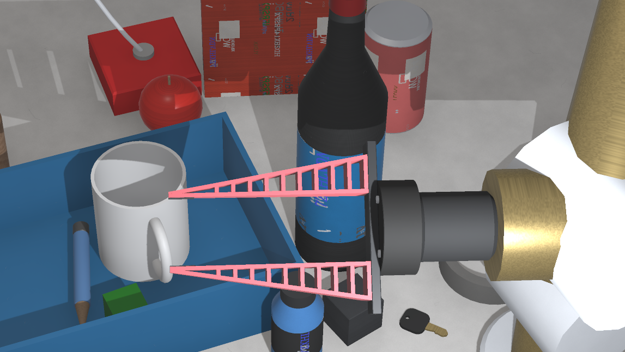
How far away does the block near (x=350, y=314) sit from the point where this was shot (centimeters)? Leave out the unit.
137.9
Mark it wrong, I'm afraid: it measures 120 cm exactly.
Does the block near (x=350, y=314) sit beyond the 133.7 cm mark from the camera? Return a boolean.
false
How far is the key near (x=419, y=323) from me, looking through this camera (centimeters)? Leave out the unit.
123.4
